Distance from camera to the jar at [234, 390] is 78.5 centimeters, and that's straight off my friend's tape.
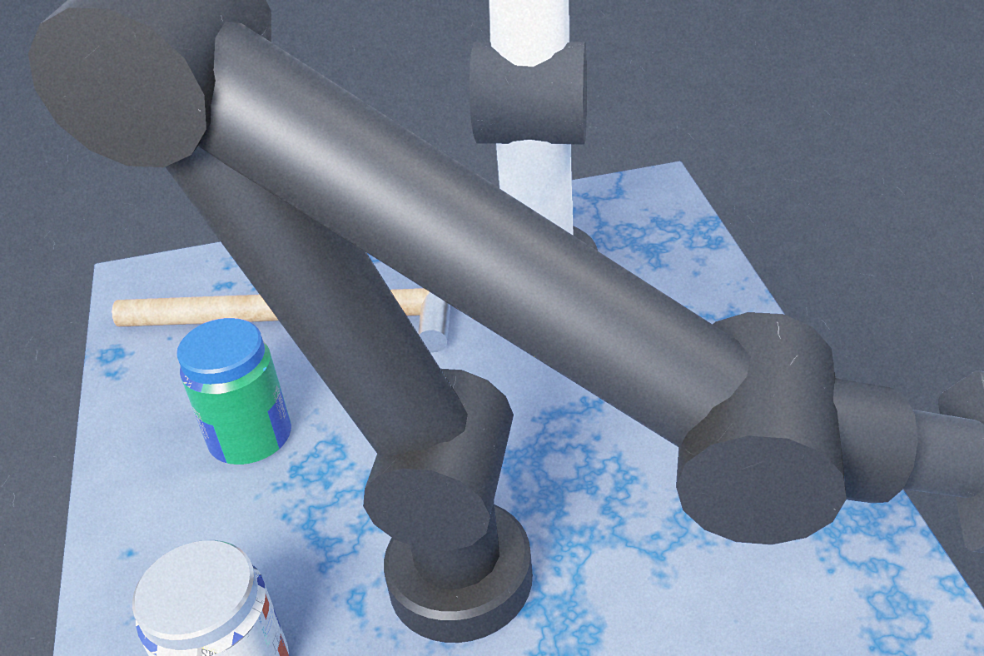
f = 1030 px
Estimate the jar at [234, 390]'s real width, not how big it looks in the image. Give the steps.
Distance from the camera: about 78.5 cm (given)
Endpoints: (191, 405), (277, 376)
Size in pixels = sqrt((277 - 191)^2 + (405 - 376)^2) = 91 px
Physical size = distance from the camera * size in pixels / focal length = 78.5 * 91 / 1030 = 6.9 cm
